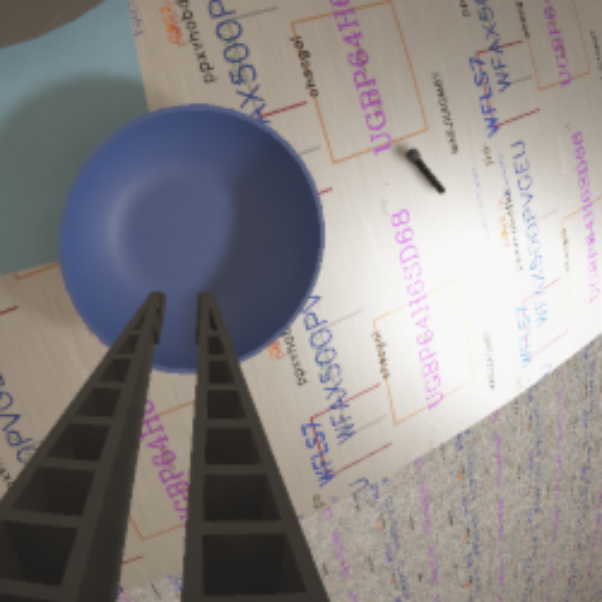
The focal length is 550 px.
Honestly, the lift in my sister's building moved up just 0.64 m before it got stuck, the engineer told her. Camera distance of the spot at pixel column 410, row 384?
0.395 m.
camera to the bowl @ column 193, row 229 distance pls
0.295 m.
